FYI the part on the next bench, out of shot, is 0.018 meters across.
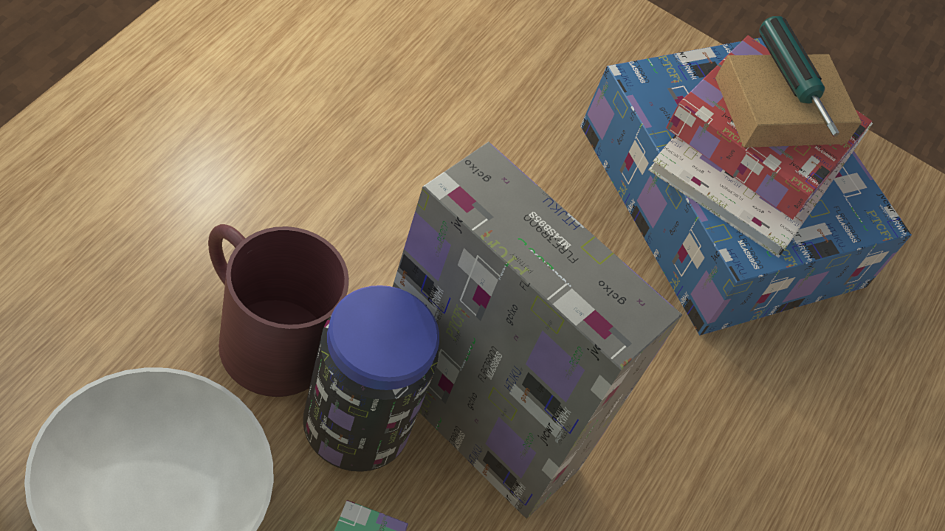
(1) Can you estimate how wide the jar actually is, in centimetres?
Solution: 7.2
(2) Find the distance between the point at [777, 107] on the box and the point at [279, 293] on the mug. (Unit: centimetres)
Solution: 40
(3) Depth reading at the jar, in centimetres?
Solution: 77.4
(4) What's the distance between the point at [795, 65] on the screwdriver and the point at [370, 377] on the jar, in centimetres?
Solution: 42.1
